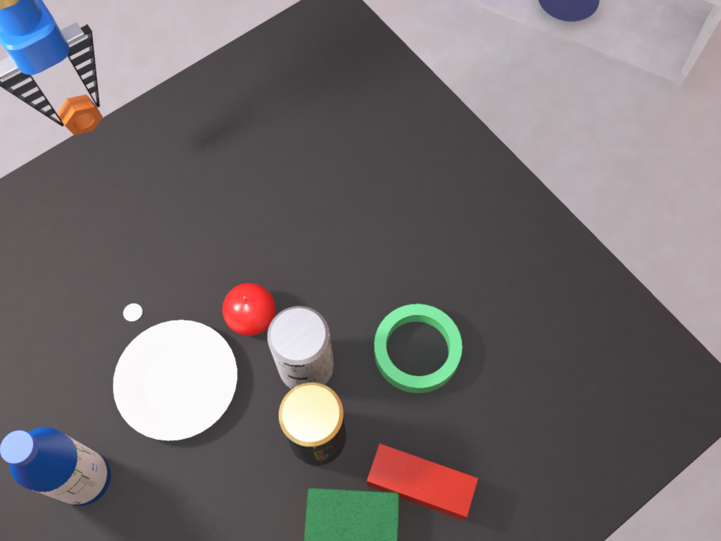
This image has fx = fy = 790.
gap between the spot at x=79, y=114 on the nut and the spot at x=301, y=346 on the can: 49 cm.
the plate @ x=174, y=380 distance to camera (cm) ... 129.4
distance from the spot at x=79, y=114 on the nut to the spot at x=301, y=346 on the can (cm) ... 49
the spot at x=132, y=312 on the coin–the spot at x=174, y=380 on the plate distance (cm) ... 14.6
